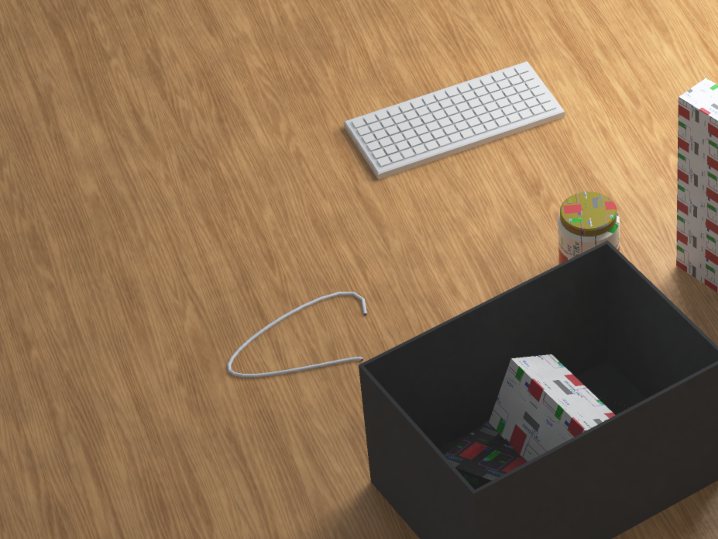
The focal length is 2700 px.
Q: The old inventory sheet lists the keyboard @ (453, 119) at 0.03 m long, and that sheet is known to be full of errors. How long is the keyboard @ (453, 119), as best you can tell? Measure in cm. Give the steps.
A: Depth: about 398.4 cm
Opposite edges: (359, 151), (547, 88)
Apparent span = sqrt((547 - 359)^2 + (151 - 88)^2) = 198 px
True span = depth * apparent span / focal length = 398.4 * 198 / 2700 = 29.2 cm
